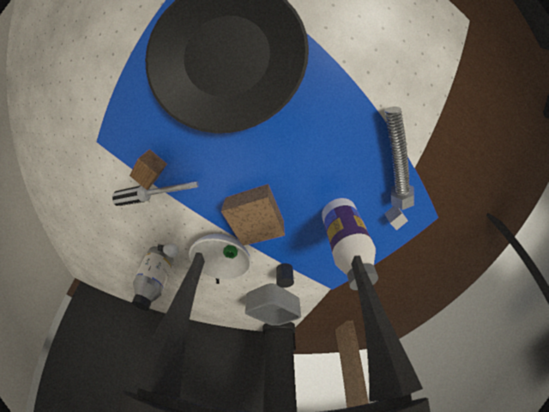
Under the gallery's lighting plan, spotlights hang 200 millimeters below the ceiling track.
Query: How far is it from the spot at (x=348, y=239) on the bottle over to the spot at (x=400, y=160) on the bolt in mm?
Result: Roughly 108 millimeters.
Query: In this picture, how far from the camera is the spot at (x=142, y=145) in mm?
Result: Roughly 210 millimeters from the viewpoint.
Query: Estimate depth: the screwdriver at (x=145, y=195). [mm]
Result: Roughly 231 millimeters from the viewpoint.
